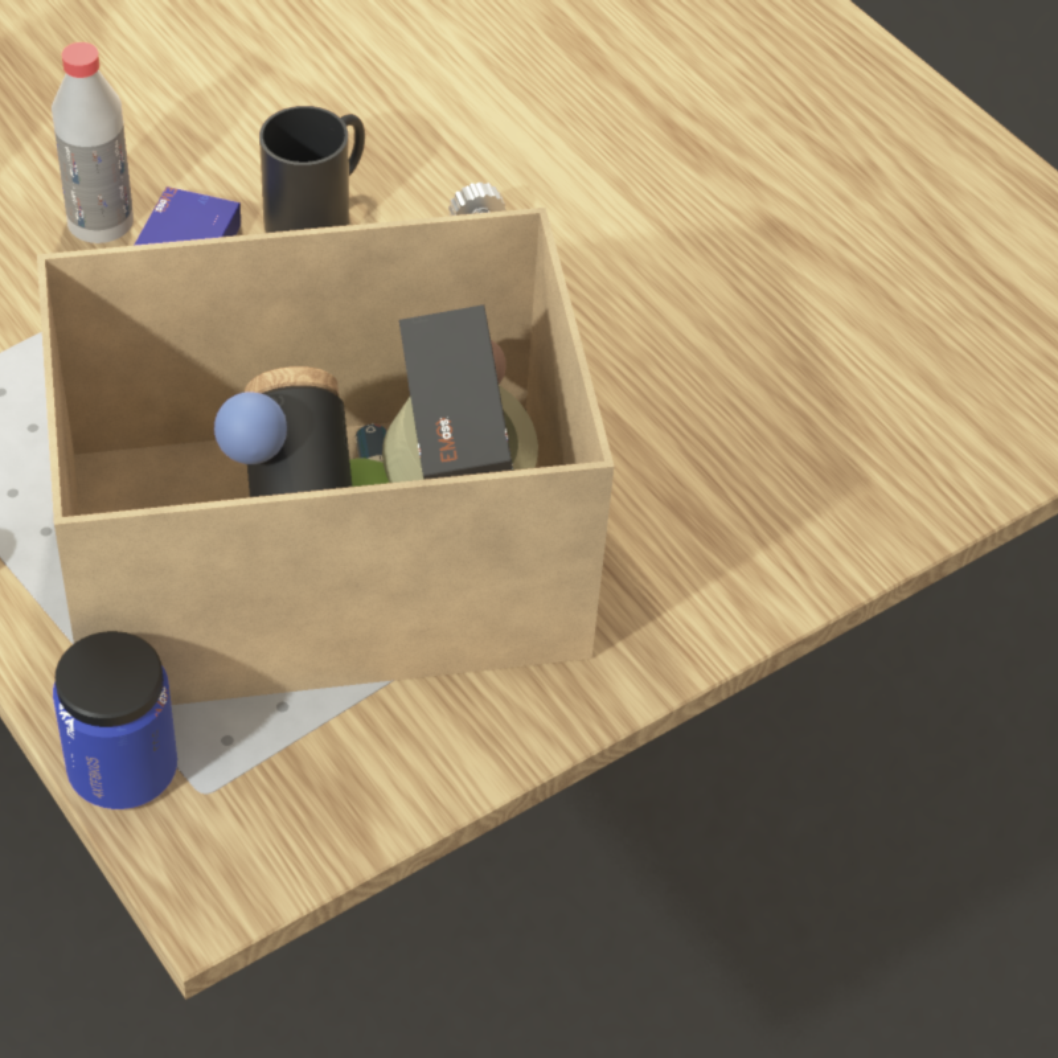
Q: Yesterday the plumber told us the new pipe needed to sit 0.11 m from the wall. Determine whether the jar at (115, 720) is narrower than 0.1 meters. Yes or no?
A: Yes
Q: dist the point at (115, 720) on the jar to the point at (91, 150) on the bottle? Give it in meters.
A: 0.59 meters
